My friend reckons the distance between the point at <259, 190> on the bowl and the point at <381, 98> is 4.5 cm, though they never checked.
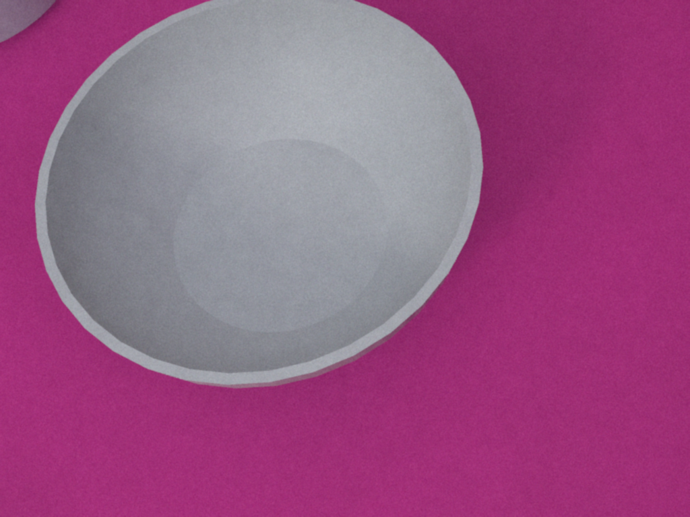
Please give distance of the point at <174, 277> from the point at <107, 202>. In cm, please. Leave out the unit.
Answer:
3
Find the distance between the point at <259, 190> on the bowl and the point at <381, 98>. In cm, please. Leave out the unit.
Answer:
4.8
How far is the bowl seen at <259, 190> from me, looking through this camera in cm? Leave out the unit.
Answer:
32.9
